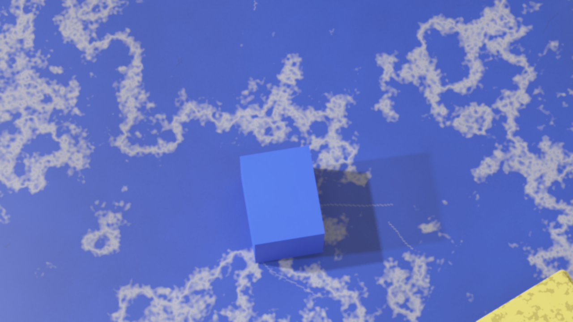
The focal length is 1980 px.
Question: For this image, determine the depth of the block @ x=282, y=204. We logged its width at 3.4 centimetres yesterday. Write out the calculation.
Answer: True span = 3.4 cm, as given
Opposite edges: (247, 210), (318, 198)
Apparent span = sqrt((318 - 247)^2 + (210 - 198)^2) = 72 px
Depth = focal length * true span / apparent span = 1980 * 3.4 / 72 = 93.5 cm
